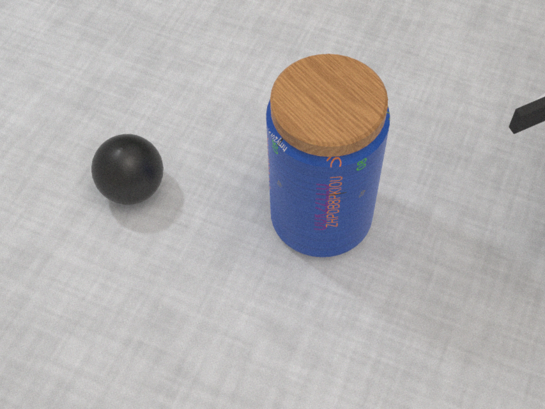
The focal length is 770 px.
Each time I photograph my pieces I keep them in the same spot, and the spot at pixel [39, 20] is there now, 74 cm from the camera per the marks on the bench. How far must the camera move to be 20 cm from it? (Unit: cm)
That comes to 54 cm.
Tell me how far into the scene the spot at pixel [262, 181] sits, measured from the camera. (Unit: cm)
64.2 cm.
